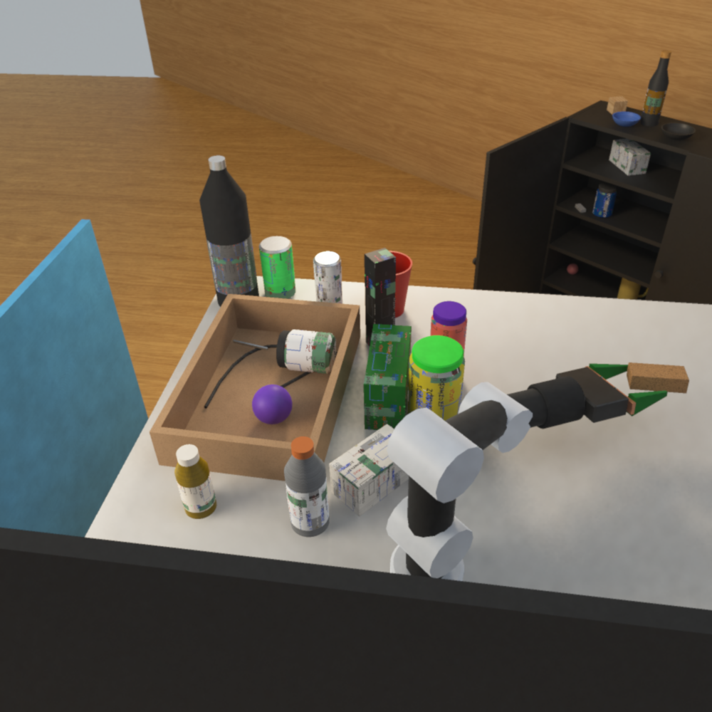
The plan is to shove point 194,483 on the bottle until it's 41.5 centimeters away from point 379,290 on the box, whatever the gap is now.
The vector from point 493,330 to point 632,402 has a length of 37.6 centimeters.
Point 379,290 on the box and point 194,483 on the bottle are 47.5 centimeters apart.
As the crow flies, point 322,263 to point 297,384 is 24.1 centimeters.
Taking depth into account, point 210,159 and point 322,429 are 55.9 centimeters apart.
